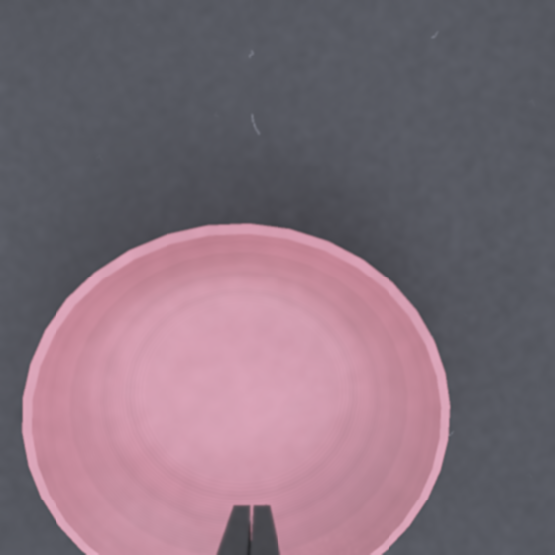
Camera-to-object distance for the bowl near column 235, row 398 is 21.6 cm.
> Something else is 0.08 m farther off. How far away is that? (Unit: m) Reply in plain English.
That would be 0.296 m.
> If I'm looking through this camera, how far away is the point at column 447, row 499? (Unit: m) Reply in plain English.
It's 0.241 m away.
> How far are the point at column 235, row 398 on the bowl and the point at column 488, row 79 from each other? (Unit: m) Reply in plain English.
Straight line: 0.182 m.
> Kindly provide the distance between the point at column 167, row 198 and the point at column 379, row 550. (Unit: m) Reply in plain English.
I get 0.182 m.
